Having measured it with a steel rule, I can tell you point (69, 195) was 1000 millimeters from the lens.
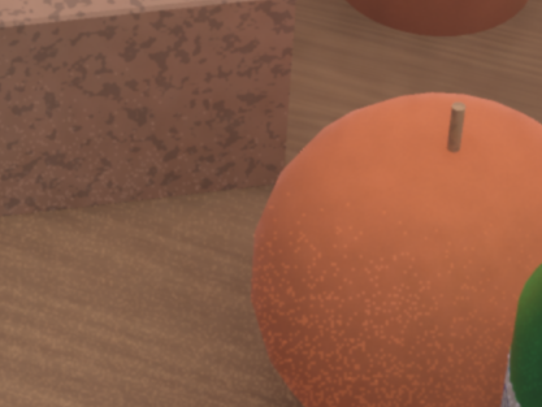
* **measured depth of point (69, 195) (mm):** 1000
